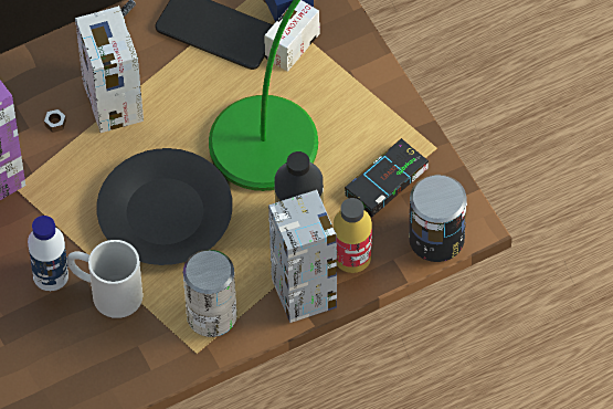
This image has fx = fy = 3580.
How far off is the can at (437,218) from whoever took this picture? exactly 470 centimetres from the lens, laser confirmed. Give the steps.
Distance: about 470.0 cm, as given
No estimate is needed, so the answer is 470.0 cm.
